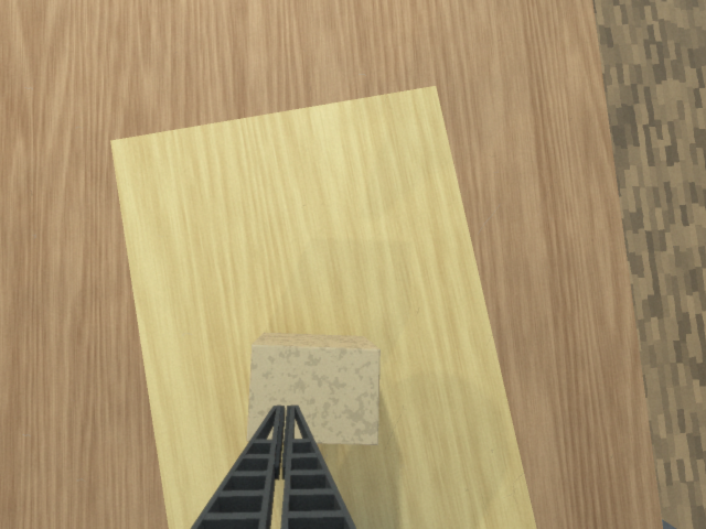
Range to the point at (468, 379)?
9.1 inches
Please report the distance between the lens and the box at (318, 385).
6.5 inches
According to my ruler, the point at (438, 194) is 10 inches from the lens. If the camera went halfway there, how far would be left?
5 inches
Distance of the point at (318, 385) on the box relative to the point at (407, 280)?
4.1 inches
